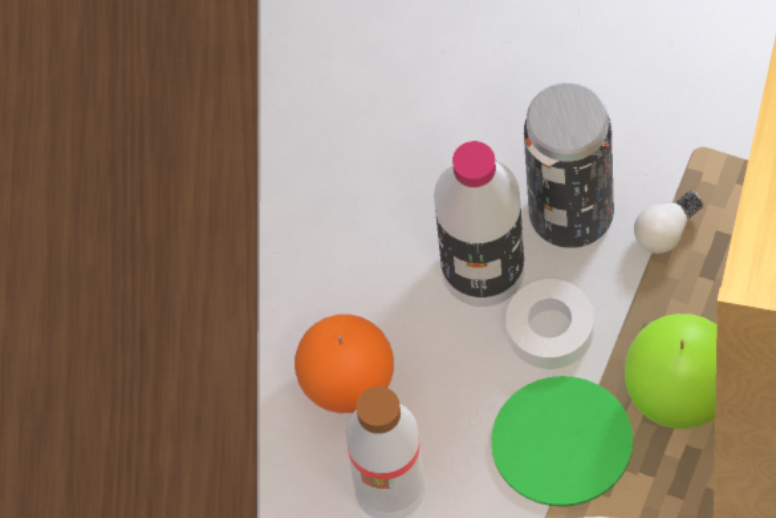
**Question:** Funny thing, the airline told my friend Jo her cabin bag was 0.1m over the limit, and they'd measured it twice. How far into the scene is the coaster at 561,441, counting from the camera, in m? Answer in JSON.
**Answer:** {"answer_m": 3.13}

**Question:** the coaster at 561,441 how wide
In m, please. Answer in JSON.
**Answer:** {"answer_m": 0.1}

